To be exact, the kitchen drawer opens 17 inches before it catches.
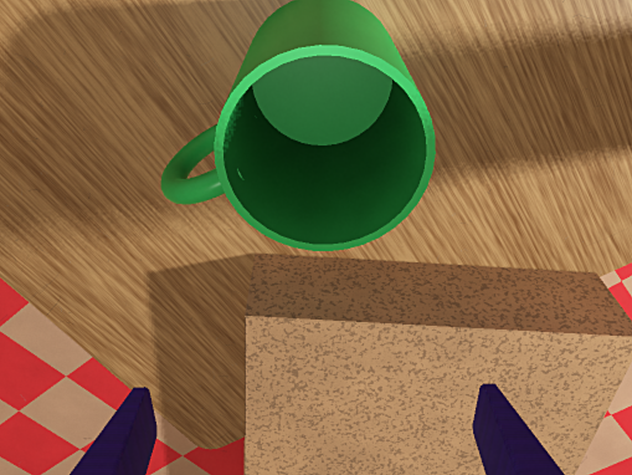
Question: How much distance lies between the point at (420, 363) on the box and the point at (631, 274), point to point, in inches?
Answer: 5.8 inches

